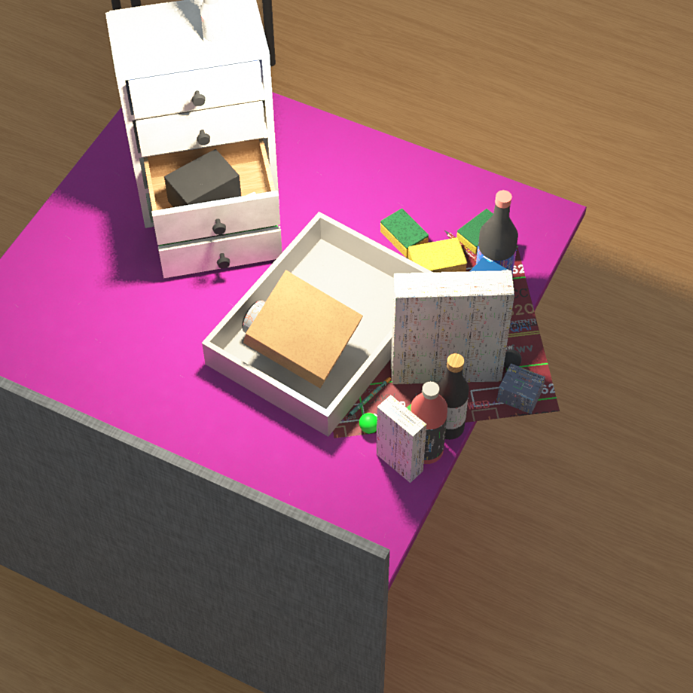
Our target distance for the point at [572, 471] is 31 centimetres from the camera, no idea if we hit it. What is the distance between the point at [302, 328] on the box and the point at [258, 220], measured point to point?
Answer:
27 centimetres.
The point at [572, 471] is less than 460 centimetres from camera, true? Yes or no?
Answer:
Yes.
